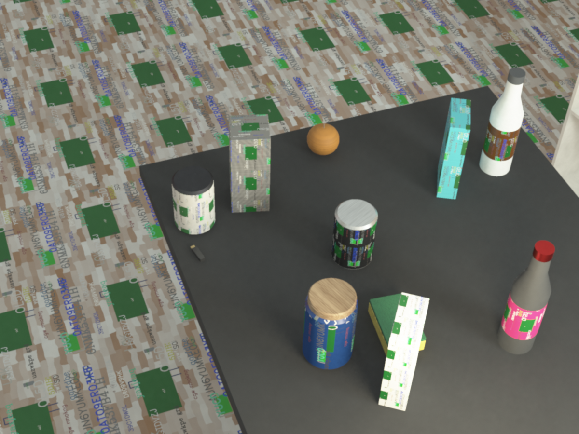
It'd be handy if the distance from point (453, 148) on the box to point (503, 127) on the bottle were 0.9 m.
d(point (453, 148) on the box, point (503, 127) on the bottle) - 0.12 m.
